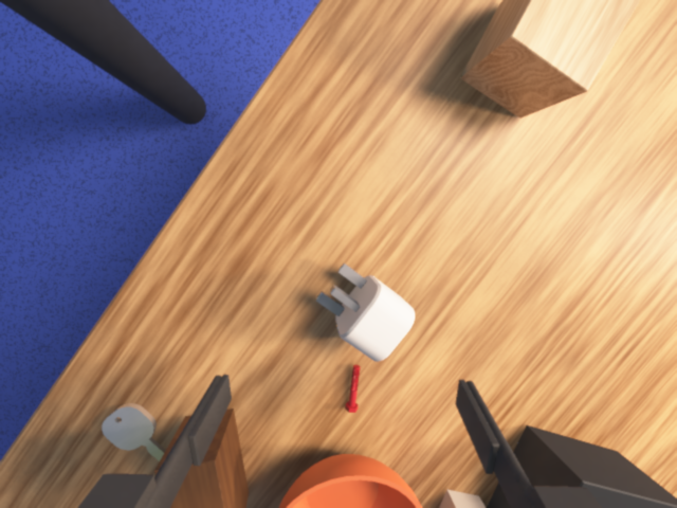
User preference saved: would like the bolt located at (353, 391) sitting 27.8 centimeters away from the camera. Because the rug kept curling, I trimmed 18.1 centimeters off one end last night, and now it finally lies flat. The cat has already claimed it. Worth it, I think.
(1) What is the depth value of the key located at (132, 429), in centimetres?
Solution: 19.3 cm
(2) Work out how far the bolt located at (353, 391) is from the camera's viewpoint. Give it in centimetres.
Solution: 20.2 cm
